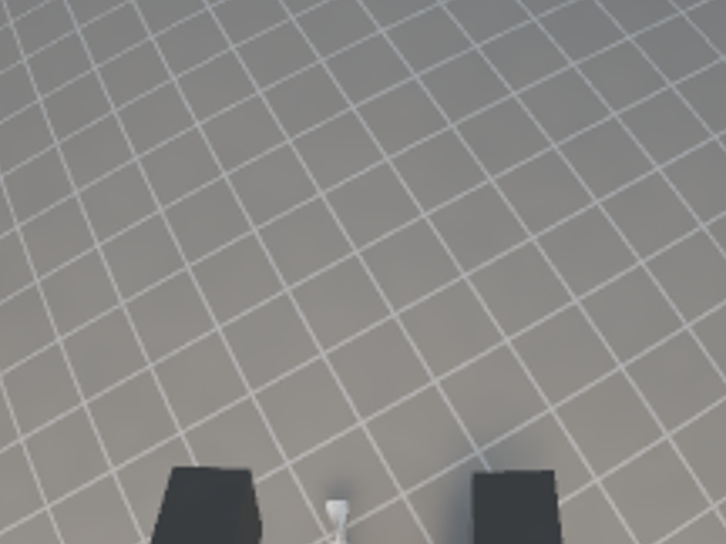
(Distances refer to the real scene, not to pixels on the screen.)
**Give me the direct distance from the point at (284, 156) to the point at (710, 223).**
Taking depth into account, the point at (284, 156) and the point at (710, 223) are 6.5 inches apart.

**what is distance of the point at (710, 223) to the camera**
Along the camera's viewing axis, the point at (710, 223) is 12.3 inches out.

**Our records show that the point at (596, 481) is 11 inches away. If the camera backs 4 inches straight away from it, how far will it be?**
That comes to 15 inches.

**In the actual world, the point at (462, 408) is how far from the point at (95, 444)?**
The distance from the point at (462, 408) to the point at (95, 444) is 5.2 inches.

